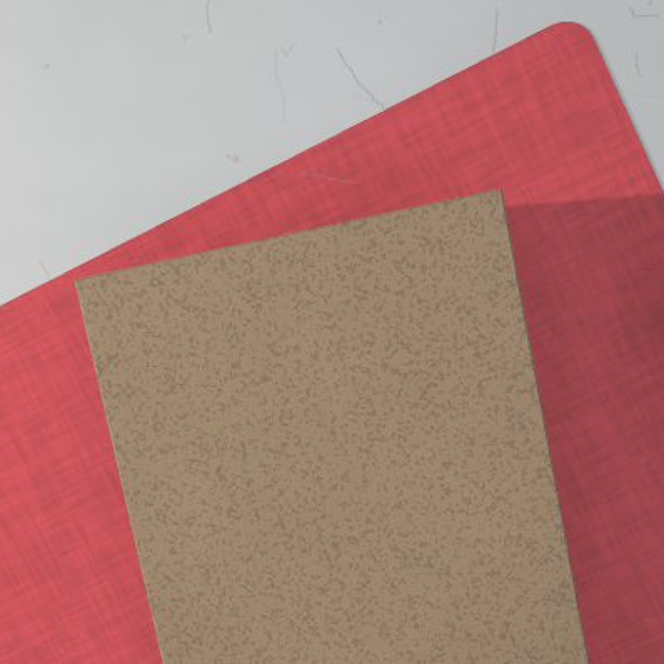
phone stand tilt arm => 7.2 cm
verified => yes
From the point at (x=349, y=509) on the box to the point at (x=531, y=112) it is 15.4 cm.
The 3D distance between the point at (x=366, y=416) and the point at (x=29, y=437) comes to 13.2 cm.
